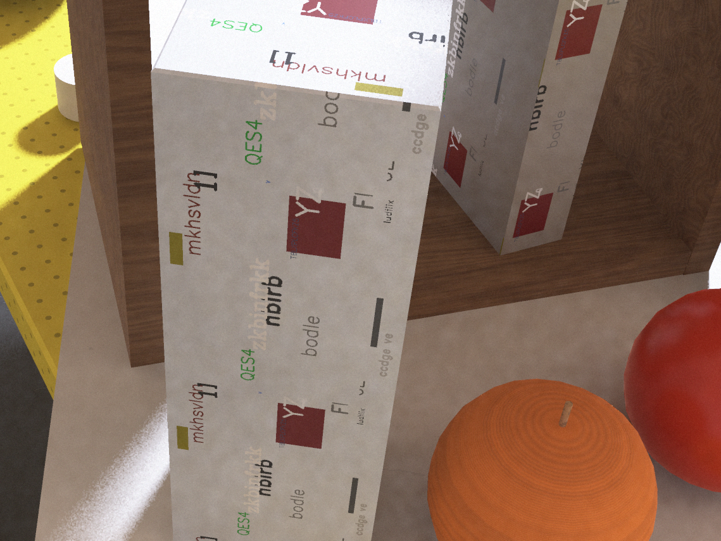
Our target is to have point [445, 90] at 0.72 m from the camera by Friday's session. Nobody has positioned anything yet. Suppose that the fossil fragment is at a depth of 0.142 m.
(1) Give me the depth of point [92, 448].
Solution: approx. 0.423 m
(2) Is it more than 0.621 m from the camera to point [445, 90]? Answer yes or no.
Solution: no
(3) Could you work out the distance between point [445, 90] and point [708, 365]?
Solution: approx. 0.191 m
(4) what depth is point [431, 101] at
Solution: approx. 0.262 m
